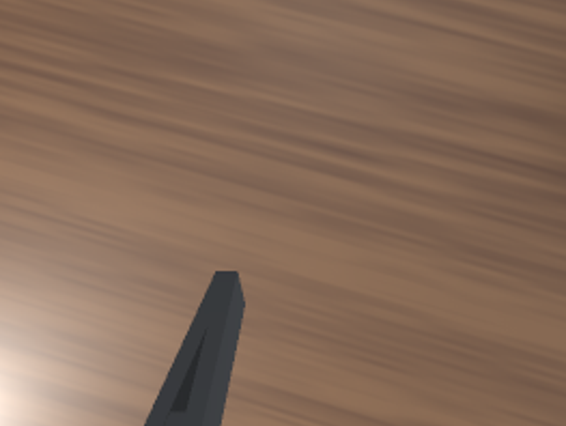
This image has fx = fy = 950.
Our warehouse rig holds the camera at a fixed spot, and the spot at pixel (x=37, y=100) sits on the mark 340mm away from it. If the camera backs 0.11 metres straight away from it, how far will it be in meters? It works out to 0.45 metres.
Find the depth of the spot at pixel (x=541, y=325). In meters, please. The camera is 0.298 metres from the spot at pixel (x=541, y=325).
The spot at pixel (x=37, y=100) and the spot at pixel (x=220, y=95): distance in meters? It comes to 0.066 metres.
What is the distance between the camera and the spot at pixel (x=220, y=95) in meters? The depth is 0.319 metres.
